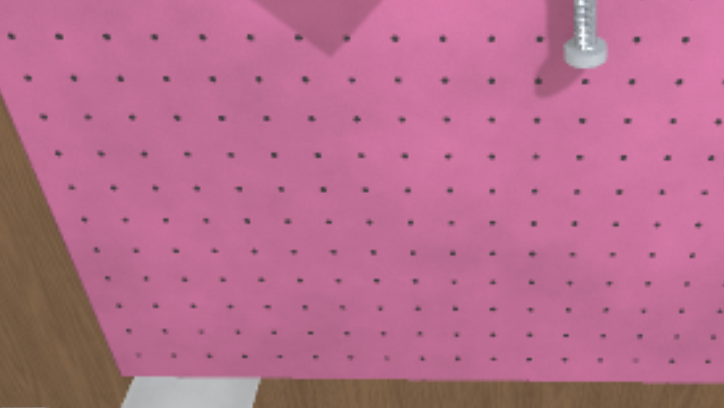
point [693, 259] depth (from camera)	0.37 metres.
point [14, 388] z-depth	1.81 metres.
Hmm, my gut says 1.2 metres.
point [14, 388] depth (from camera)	1.81 metres.
